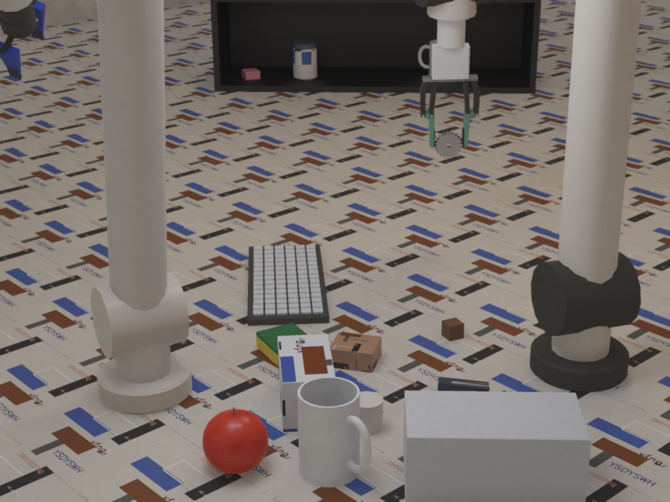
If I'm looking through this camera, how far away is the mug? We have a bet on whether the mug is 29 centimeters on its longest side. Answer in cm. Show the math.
Real span ≈ 13.4 cm
Edges: (333, 376), (335, 486)
Apparent span = √((335 − 333)² + (486 − 376)²) = 110 px
Focal length ≈ 1110 px
Depth = focal length × real span / apparent span = 1110 × 13.4 / 110 = 135.2 cm
